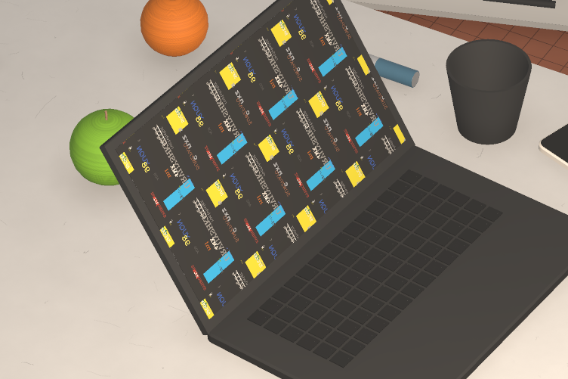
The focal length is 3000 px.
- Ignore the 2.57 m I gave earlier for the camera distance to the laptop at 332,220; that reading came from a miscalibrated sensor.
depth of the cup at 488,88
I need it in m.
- 3.03 m.
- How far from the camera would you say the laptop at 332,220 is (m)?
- 2.9 m.
